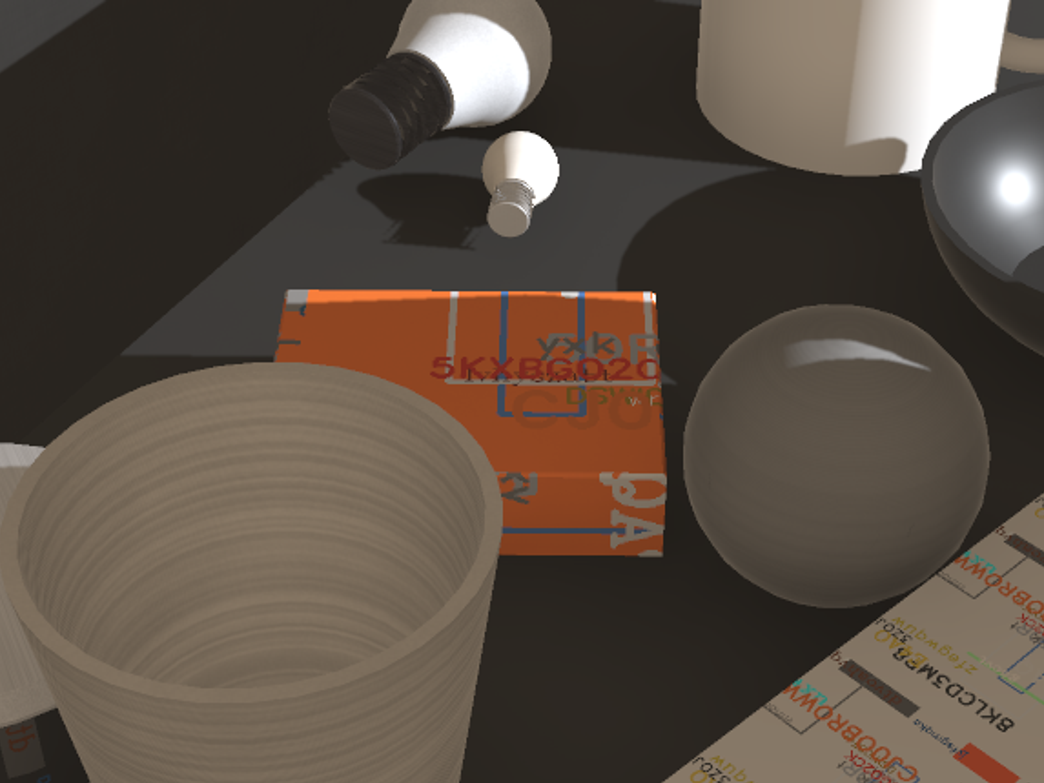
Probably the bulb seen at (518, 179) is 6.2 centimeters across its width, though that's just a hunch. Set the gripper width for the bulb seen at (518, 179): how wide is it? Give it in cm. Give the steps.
Depth ≈ 56.6 cm
Opposite edges: (485, 183), (554, 183)
Size in pixels = 554 - 485 = 69 px
Focal length ≈ 2030 px
True size = depth × size in pixels / focal length = 56.6 × 69 / 2030 = 1.9 cm
